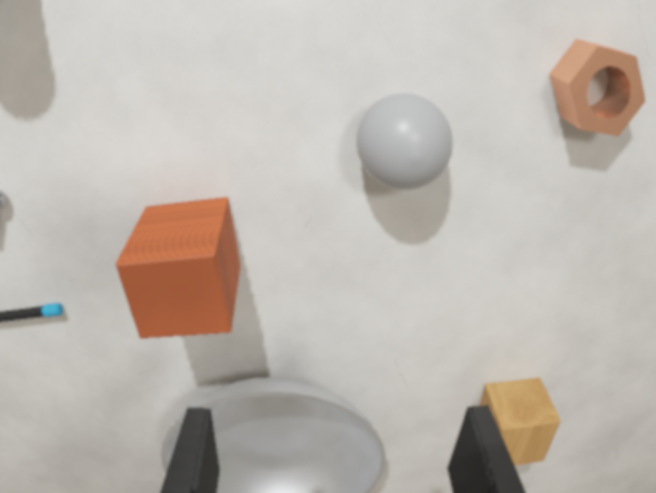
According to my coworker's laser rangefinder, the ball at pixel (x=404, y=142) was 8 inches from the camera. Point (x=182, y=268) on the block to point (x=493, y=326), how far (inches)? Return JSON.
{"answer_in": 8}

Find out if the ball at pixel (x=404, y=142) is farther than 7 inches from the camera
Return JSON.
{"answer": true}

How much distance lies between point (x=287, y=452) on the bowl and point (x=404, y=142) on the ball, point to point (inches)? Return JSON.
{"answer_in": 9}

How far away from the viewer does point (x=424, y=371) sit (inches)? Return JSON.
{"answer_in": 13}

